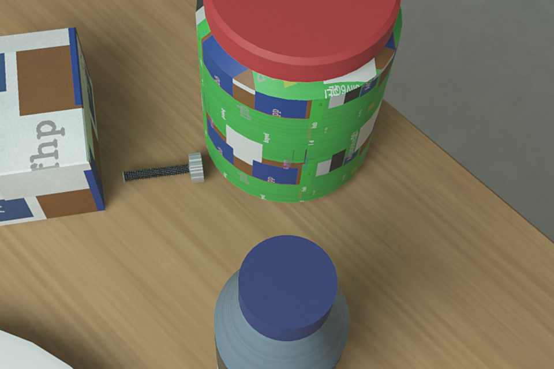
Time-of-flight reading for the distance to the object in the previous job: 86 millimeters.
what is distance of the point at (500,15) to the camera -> 1356 millimeters, roughly.
